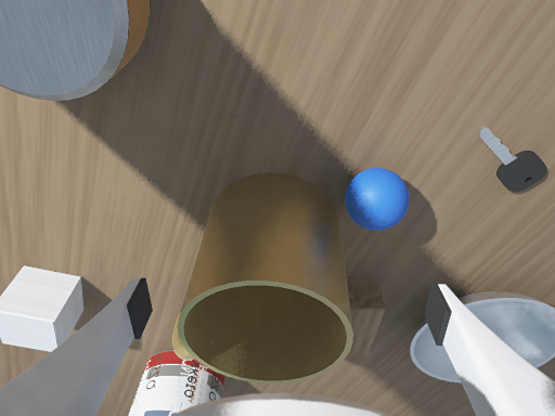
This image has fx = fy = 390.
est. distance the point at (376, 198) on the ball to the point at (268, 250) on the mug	6.3 cm
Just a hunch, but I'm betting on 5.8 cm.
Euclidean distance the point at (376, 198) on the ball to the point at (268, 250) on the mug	6.3 cm
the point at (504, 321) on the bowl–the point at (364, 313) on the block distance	12 cm
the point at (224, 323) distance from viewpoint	23 cm
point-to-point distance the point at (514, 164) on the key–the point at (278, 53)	14.1 cm
